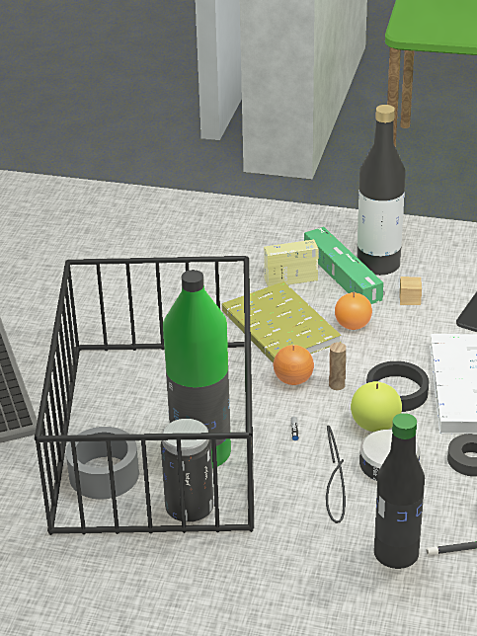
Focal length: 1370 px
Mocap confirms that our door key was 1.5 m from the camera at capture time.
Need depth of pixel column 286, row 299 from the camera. around 2.29 m
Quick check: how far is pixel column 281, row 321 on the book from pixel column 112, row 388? around 0.31 m
